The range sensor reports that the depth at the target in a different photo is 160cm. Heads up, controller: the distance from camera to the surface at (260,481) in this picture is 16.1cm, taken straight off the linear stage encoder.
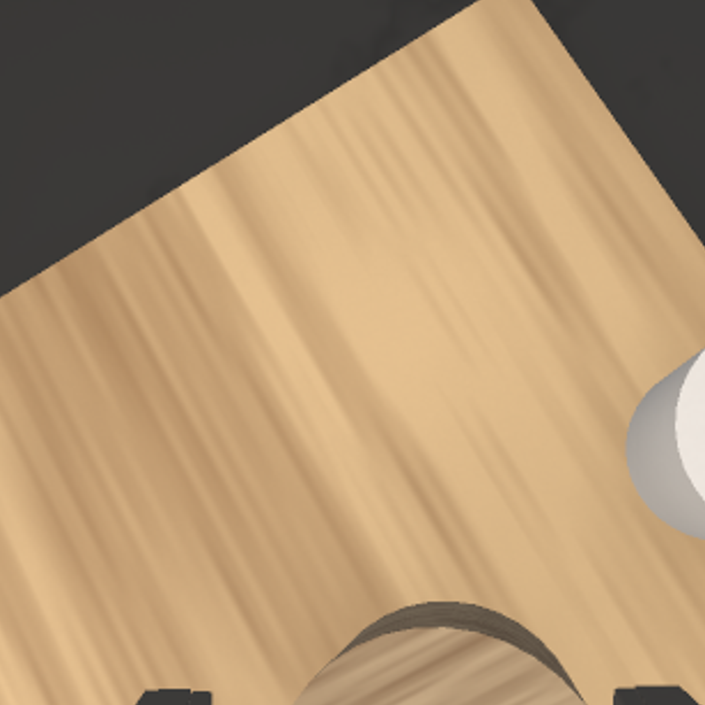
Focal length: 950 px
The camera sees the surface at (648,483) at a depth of 14.1cm.
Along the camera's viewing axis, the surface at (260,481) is 16.1cm out.
